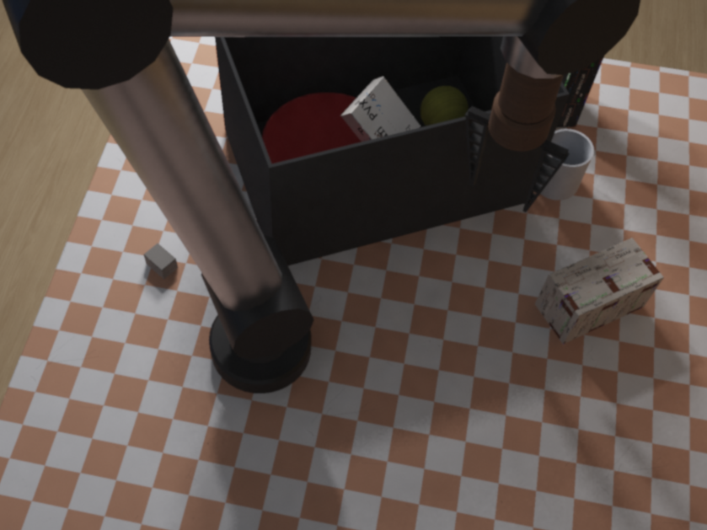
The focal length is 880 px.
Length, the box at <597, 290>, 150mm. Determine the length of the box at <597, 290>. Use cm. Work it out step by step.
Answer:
Physical size = 15.0 cm (from the question)
There's nothing to calculate: the length is 15.0 cm.
